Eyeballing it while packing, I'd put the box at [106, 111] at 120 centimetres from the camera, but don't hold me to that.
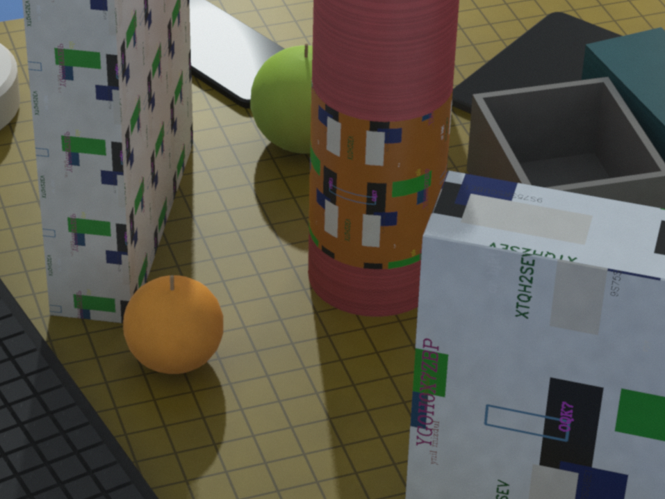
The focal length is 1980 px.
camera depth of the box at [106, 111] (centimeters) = 118
